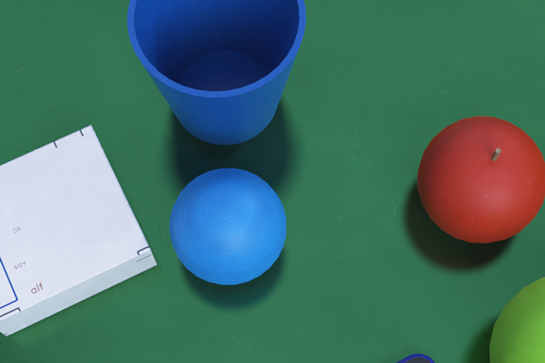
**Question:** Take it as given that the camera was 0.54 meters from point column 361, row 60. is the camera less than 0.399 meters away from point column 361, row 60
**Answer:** no

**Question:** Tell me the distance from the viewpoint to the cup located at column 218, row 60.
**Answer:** 0.536 meters

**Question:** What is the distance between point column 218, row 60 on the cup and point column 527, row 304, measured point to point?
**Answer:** 0.212 meters

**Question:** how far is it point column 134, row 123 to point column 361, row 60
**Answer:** 0.129 meters

